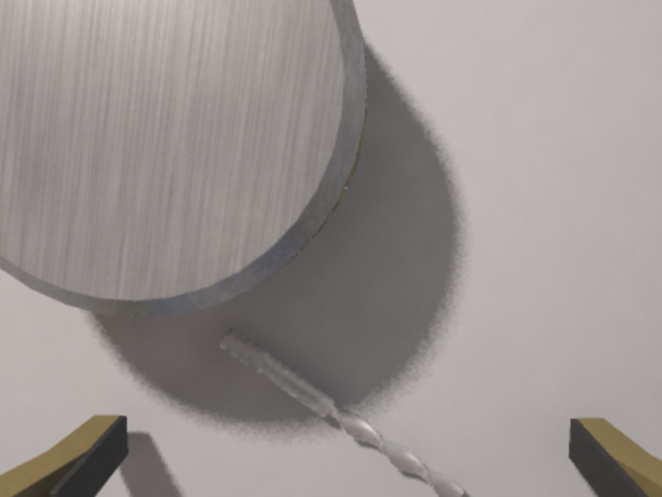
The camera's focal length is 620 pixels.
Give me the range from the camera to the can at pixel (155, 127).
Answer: 10.9 cm
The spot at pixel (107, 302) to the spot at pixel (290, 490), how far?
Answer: 6.9 cm
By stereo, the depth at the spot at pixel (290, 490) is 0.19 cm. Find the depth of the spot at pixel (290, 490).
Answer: I think there's been a mix-up: it looks like 15.1 cm, not 0.19 cm.
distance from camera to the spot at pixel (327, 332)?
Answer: 14.7 cm
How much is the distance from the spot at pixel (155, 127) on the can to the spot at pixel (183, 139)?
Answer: 0.5 cm
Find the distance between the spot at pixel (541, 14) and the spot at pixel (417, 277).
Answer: 6.5 cm
